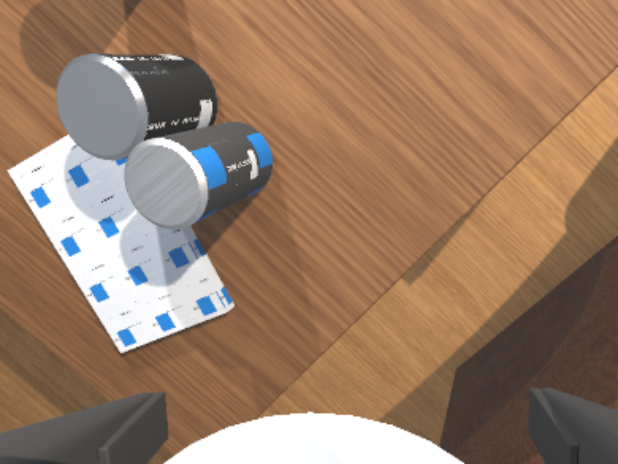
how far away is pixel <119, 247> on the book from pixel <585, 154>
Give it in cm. Approximately 87.9cm.
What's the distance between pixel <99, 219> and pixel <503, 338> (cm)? Approximately 89.2cm.
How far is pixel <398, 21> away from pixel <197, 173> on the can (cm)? Approximately 19.7cm.
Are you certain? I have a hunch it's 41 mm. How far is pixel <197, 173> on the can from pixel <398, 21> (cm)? Approximately 19.7cm.
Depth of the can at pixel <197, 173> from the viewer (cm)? Approximately 41.1cm.
